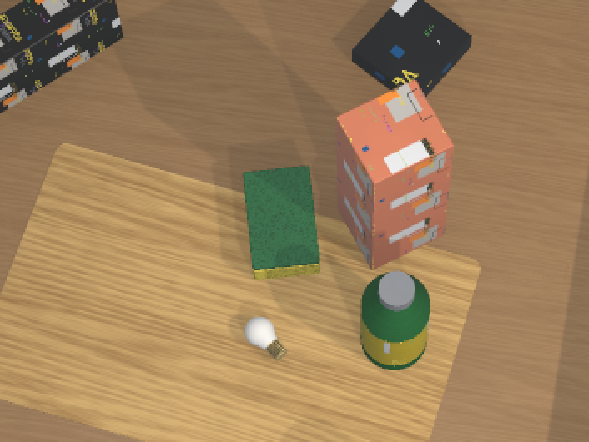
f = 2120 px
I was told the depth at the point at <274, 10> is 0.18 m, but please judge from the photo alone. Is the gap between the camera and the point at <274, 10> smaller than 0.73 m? no
